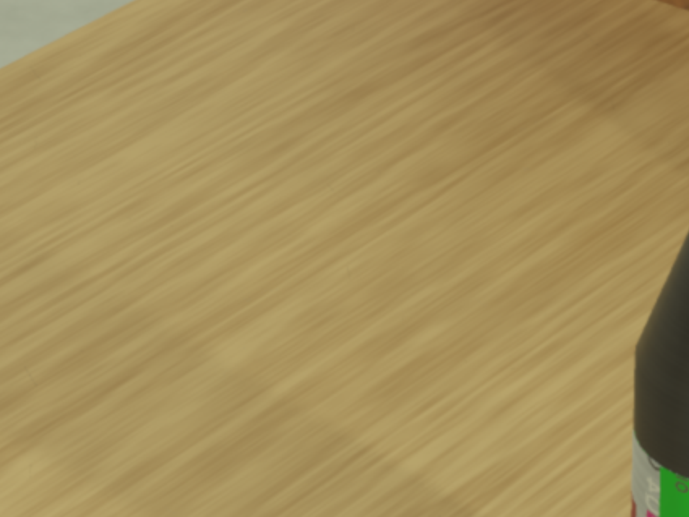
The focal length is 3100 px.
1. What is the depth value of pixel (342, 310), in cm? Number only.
112.7
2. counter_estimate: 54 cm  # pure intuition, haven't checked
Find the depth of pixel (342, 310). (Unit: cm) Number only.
112.7
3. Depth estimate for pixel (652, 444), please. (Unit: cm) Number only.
83.5
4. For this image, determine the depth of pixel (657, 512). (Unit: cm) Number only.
84.4
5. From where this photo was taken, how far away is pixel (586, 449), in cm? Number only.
104.5
